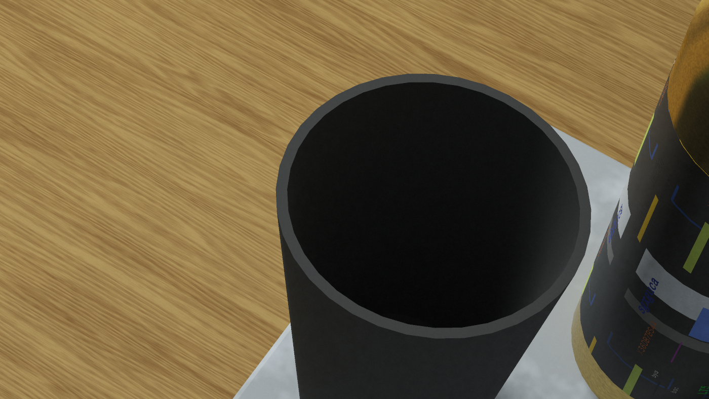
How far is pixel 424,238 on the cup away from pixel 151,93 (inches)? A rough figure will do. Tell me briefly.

Measured in 3D, the distance from pixel 424,238 on the cup to pixel 151,93 is 41in.

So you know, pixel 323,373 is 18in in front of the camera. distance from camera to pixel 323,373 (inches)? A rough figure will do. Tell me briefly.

The camera is separated from pixel 323,373 by 18in.

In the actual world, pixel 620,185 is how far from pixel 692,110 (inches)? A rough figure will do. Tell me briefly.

The distance from pixel 620,185 to pixel 692,110 is 6in.

